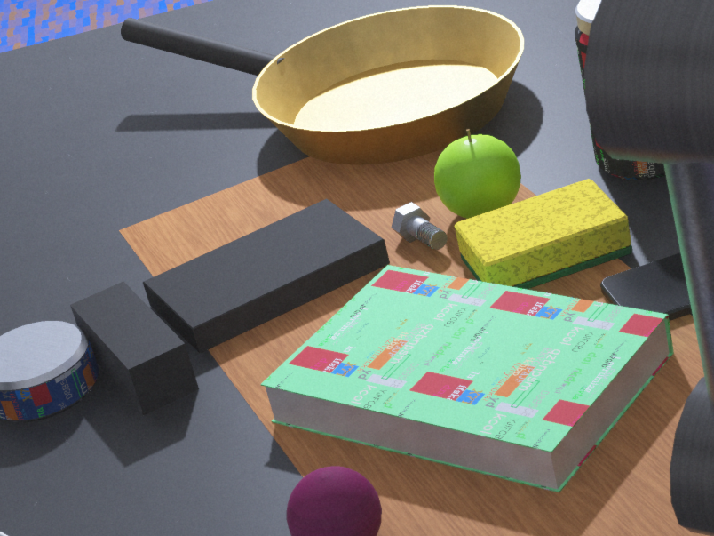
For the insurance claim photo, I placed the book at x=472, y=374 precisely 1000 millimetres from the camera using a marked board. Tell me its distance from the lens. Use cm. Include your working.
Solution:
Distance = 100.0 cm, as given
Answer: 100.0 cm
